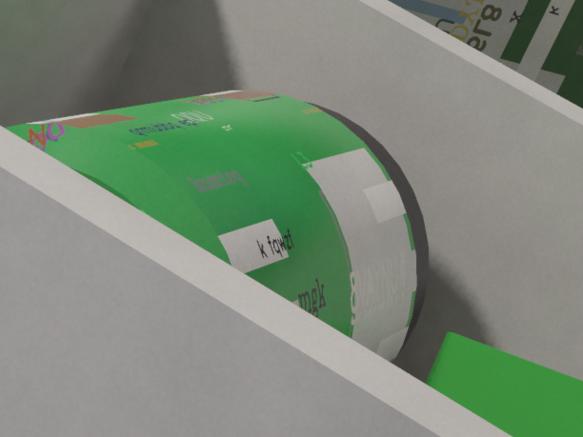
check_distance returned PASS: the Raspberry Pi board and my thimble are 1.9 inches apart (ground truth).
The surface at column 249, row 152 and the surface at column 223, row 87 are 4.1 inches apart.
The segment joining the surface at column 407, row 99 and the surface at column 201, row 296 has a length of 7.5 inches.
